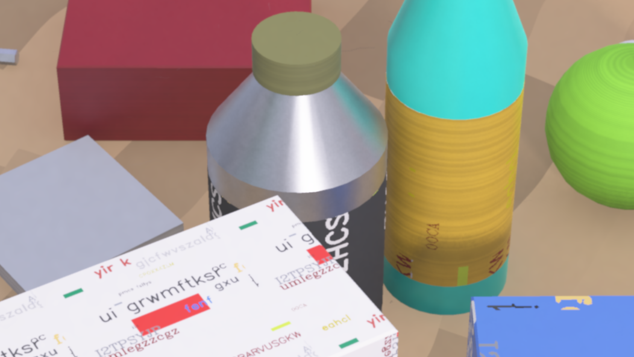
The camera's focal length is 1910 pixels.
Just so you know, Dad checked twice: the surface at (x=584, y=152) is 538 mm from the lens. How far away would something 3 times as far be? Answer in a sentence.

Going by the figure you gave, it's 1614 mm.

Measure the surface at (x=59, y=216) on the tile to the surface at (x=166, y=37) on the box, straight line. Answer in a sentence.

I get 66 mm.

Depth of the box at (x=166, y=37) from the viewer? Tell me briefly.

577 mm from the camera.

